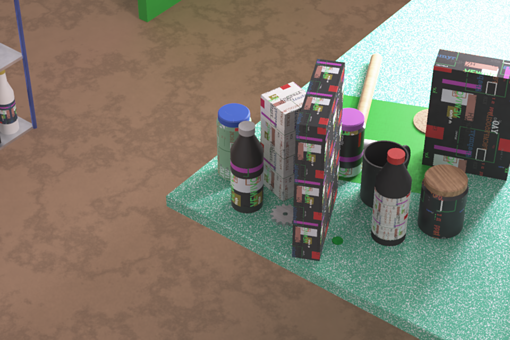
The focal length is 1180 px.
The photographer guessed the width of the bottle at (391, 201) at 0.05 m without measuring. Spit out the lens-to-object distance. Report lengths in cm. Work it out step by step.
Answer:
Real span ≈ 6.3 cm
Edges: (374, 195), (410, 198)
Apparent span = √((410 - 374)² + (198 - 195)²) = 36 px
Depth = focal length × real span / apparent span = 1180 × 6.3 / 36 = 206.5 cm
